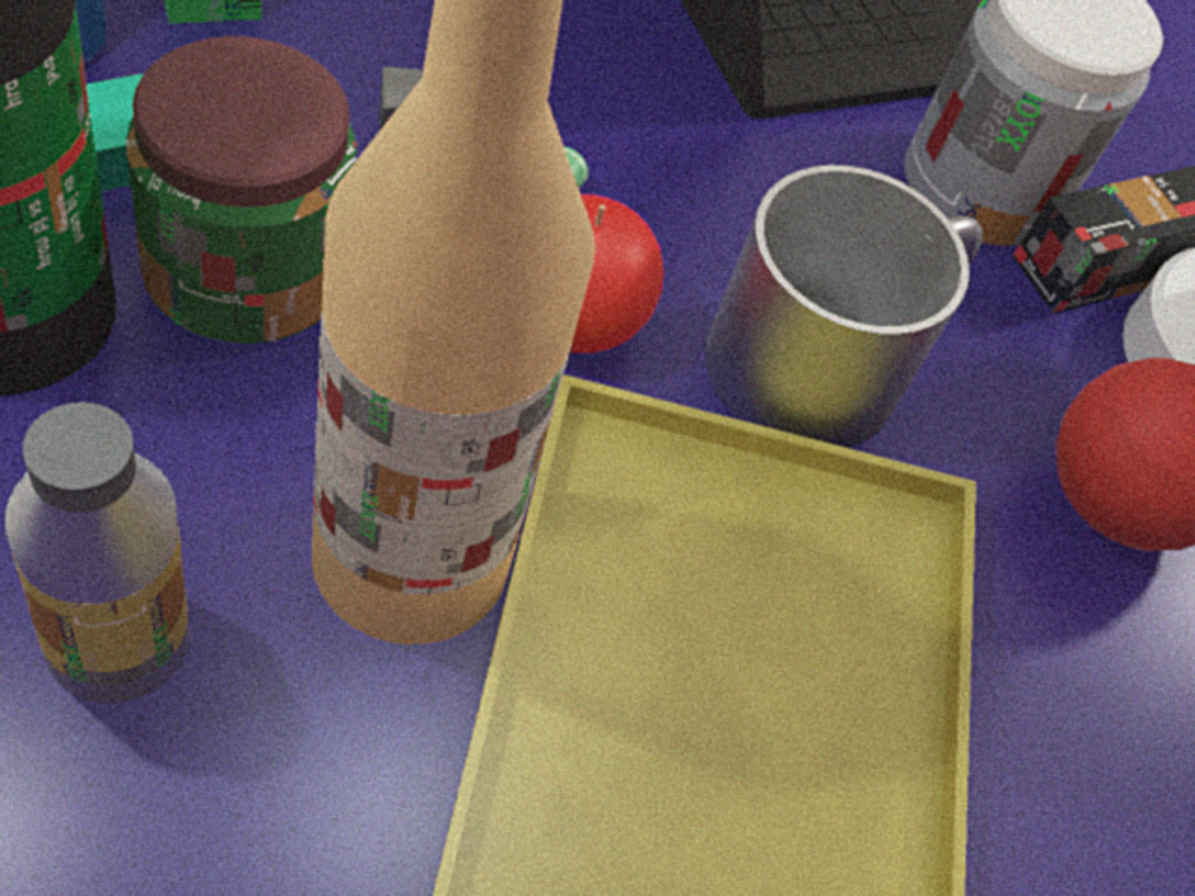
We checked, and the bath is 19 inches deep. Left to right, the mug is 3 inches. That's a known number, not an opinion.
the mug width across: 3 inches
